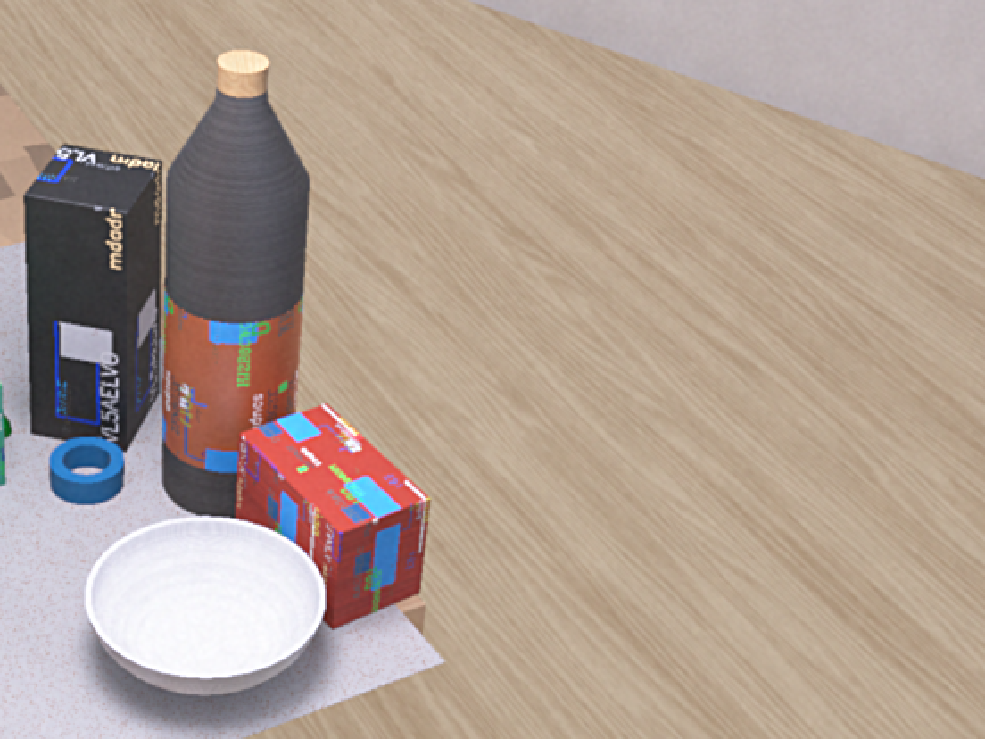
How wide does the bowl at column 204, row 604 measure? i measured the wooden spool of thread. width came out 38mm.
Approximately 141mm.
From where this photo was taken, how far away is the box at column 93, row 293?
Approximately 1256mm.
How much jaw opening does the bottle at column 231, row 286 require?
Approximately 85mm.
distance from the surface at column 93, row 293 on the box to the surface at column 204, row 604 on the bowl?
Approximately 217mm.
